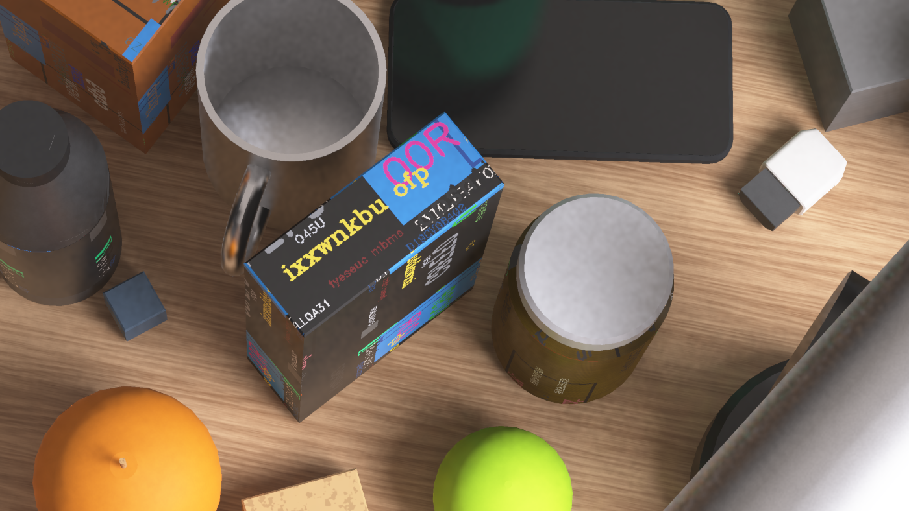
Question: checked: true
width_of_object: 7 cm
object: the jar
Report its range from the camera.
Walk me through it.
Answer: Physical span = 7.0 cm, as given
Opposite edges: (511, 255), (651, 341)
Apparent span = sqrt((651 - 511)^2 + (341 - 255)^2) = 164 px
Focal length: about 2880 px
Distance from the camera = focal length * physical span / apparent span = 2880 * 7.0 / 164 = 122.9 cm
